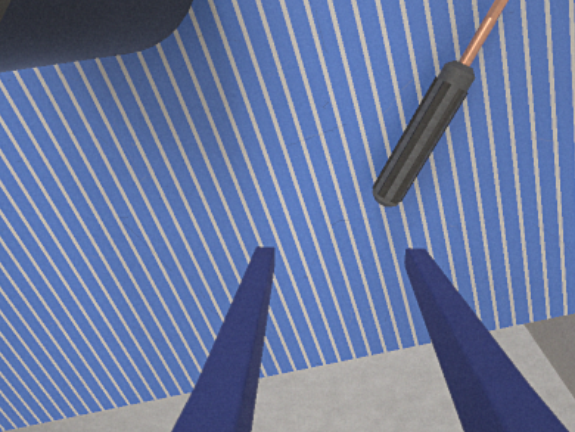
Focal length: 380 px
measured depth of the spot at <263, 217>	21.6 centimetres.
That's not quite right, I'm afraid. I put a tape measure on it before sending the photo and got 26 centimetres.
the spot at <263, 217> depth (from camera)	26 centimetres.
